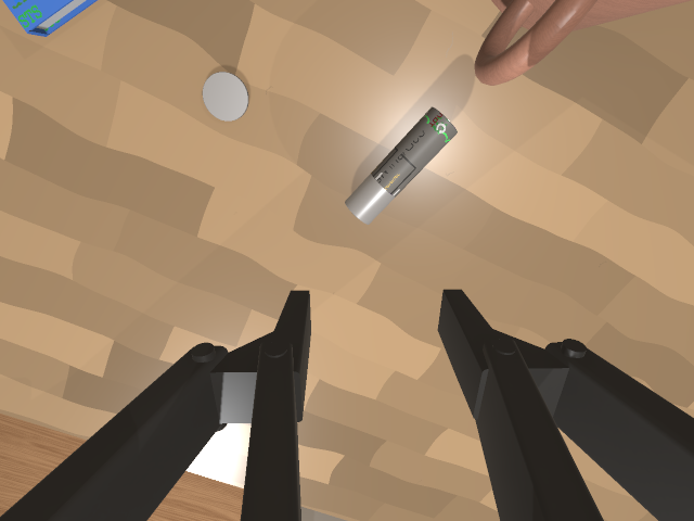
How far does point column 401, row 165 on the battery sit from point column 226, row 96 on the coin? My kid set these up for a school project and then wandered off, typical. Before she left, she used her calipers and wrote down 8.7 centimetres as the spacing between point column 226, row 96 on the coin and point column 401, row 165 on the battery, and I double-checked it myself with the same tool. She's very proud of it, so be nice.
8.7 centimetres
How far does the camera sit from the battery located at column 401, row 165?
~17.4 centimetres
